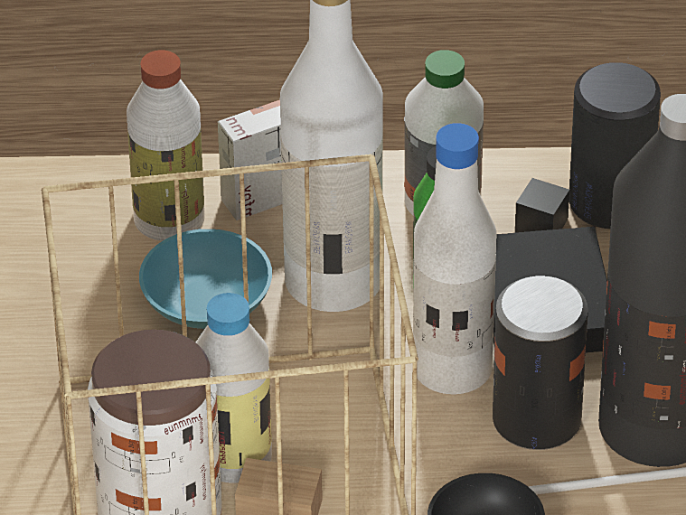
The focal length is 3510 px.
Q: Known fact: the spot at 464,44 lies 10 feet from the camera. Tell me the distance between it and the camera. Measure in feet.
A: 10
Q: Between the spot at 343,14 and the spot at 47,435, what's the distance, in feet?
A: 1
